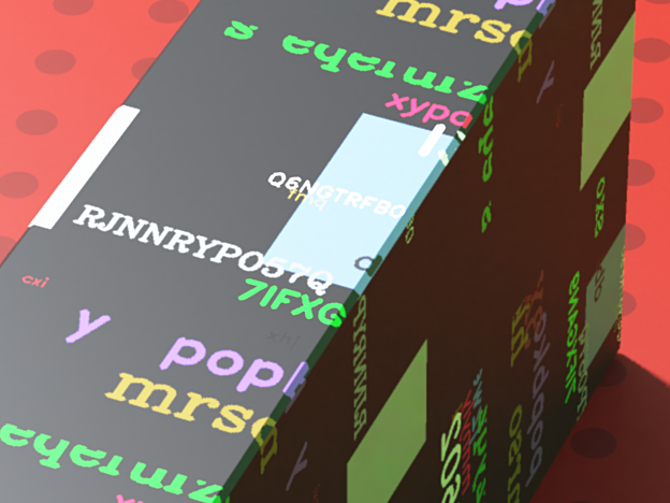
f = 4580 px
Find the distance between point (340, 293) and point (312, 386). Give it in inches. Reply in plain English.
~0.5 inches
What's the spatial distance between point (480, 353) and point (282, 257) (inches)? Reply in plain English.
My estimate is 2.2 inches.
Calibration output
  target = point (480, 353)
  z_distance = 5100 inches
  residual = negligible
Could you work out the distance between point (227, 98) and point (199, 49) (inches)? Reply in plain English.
Looks like 0.4 inches.
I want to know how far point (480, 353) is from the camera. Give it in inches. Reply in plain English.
Roughly 22.6 inches. The 5100 inches figure must have the wrong number or unit.
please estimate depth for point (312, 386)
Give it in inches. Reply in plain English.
It's roughly 20.3 inches from the lens.
